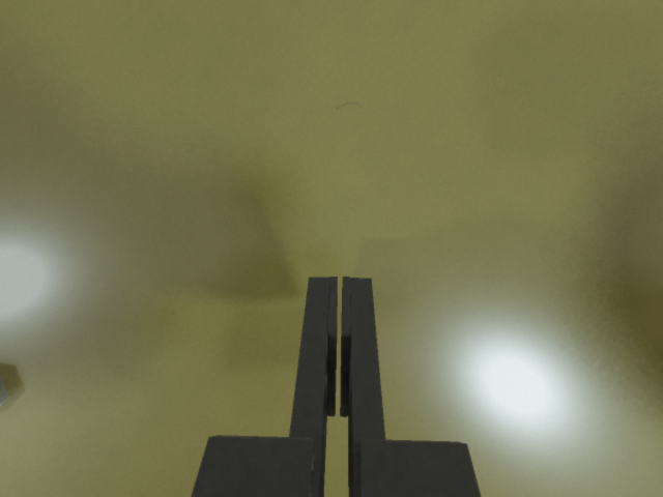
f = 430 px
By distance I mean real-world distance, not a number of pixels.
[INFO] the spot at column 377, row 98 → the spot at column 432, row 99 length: 1.6 centimeters
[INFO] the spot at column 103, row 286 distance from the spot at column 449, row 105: 10.6 centimeters
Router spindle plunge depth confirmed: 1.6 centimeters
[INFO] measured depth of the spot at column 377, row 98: 11.8 centimeters
